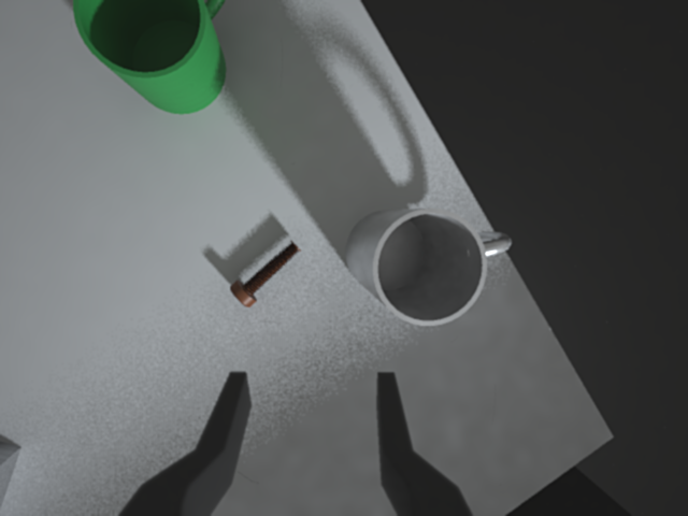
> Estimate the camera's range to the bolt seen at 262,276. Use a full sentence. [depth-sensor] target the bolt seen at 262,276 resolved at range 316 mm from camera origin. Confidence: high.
The range from the camera to the bolt seen at 262,276 is 316 mm.
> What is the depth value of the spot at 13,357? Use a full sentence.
The range from the camera to the spot at 13,357 is 313 mm.
